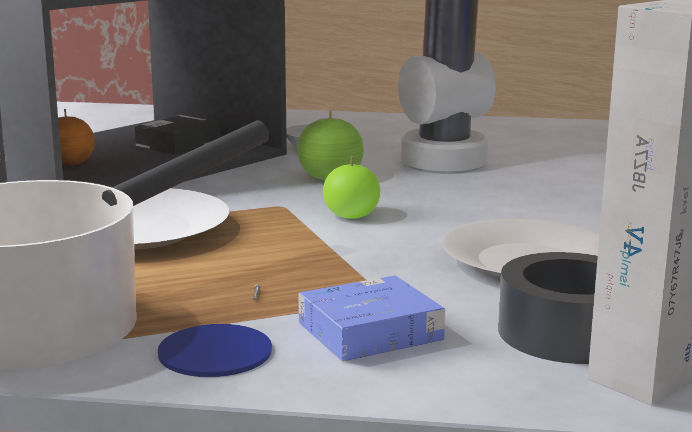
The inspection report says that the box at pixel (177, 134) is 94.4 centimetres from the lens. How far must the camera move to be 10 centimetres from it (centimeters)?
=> That would be 84.4 centimetres.
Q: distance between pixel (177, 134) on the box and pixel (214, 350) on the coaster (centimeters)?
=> I get 41.8 centimetres.
